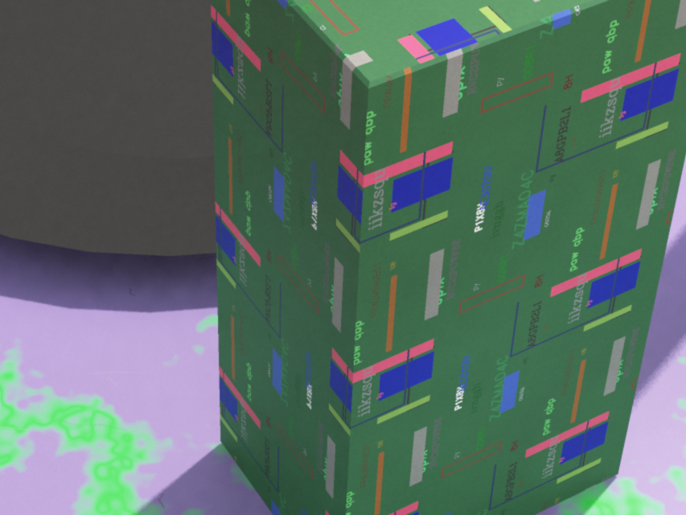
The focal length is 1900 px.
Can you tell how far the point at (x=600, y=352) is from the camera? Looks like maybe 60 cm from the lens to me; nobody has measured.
Around 47.1 cm.

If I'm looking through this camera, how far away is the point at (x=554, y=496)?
Around 50.6 cm.

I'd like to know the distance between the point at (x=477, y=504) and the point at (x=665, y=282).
Around 11.9 cm.

